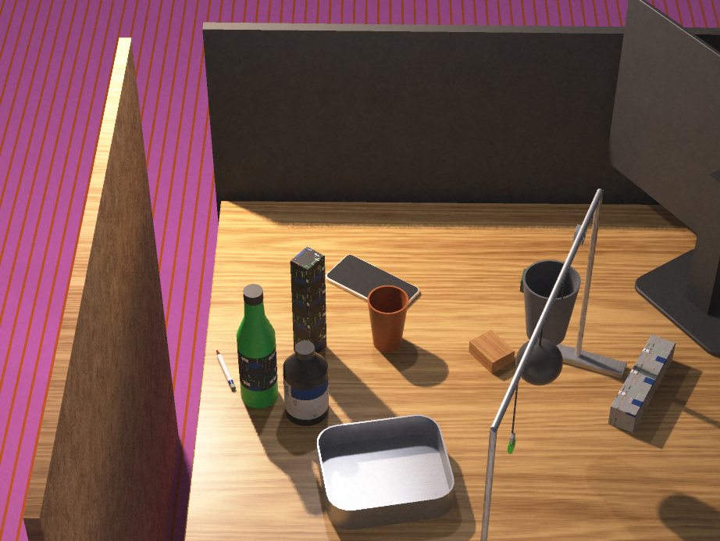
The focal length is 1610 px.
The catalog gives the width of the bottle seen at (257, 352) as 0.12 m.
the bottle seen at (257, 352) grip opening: 0.12 m
